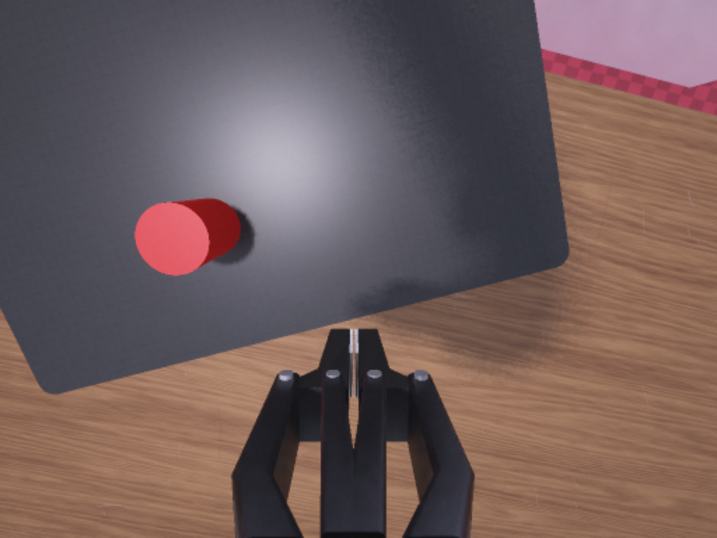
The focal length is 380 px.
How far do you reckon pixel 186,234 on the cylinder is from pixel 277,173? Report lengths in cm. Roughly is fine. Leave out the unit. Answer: 10
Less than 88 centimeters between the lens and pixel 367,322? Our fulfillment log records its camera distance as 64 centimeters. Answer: yes
